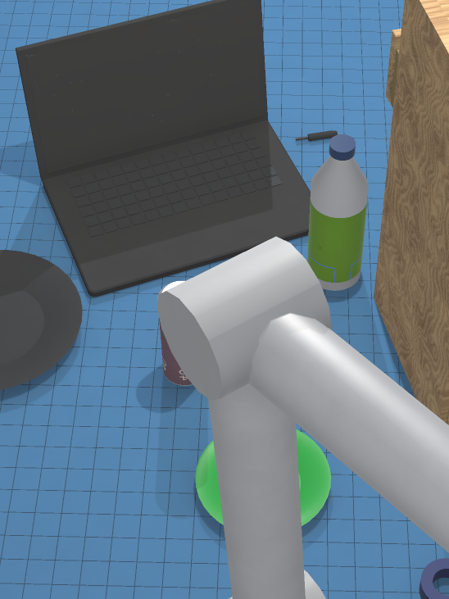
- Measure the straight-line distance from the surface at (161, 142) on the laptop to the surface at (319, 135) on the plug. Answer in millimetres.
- about 215 millimetres
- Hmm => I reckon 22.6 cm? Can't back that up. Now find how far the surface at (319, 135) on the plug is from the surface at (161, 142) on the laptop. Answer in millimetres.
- about 215 millimetres
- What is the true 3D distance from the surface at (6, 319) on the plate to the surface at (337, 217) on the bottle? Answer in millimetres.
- about 422 millimetres
